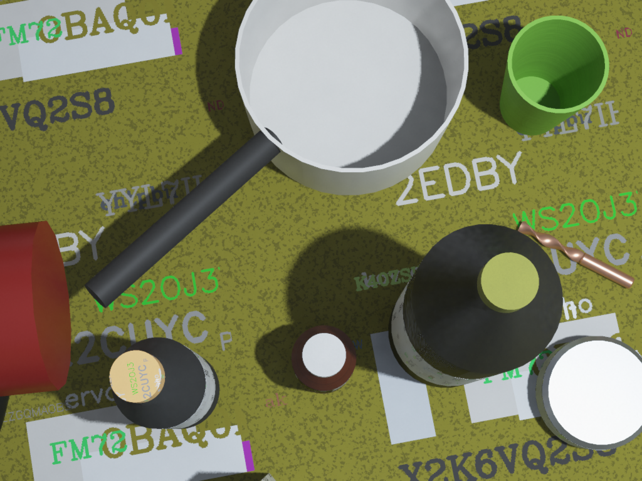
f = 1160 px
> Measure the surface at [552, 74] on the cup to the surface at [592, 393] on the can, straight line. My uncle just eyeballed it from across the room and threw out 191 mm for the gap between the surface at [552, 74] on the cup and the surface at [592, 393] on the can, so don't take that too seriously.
That's roughly 253 mm.
